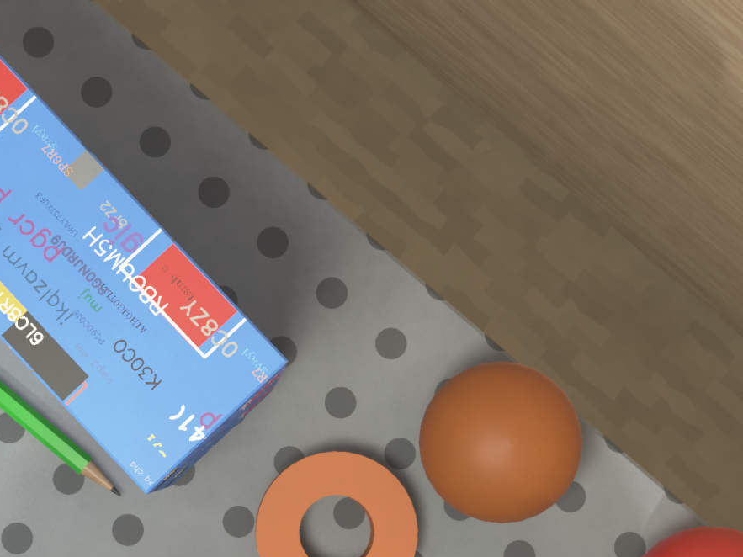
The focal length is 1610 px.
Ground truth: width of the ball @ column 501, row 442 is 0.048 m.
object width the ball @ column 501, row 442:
0.048 m
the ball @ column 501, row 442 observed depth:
0.469 m
